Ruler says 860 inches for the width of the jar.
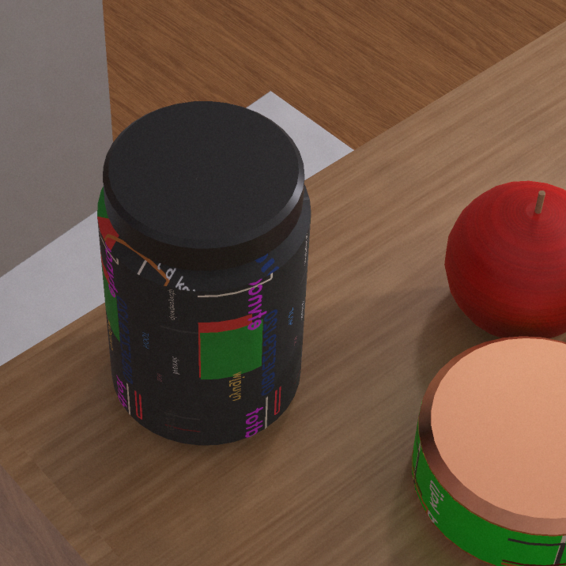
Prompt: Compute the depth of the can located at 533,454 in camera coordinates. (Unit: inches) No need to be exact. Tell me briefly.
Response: Depth: 22 inches.

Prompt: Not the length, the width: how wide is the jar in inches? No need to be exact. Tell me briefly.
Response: It looks closer to 3 inches, so I'd double-check that 860 inches.

